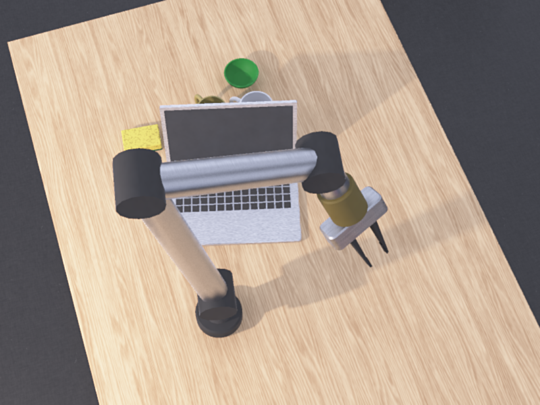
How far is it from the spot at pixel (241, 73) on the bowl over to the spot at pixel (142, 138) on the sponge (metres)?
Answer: 0.3
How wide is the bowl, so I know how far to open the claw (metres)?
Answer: 0.08
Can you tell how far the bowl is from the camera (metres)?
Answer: 2.28
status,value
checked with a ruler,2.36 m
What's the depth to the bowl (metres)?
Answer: 2.36
